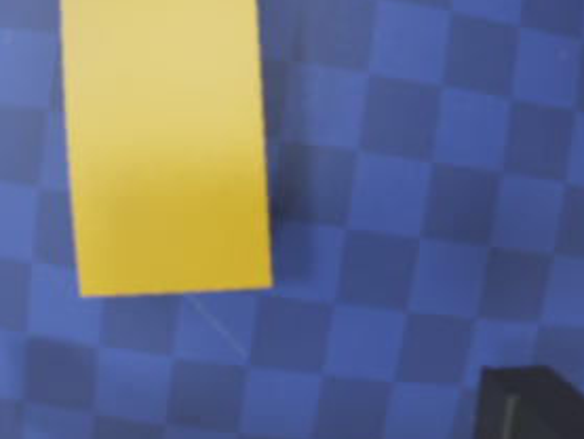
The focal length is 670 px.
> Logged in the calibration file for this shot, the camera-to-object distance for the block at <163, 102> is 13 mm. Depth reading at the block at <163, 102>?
Roughly 12.7 centimetres. The 13 mm figure must have the wrong number or unit.
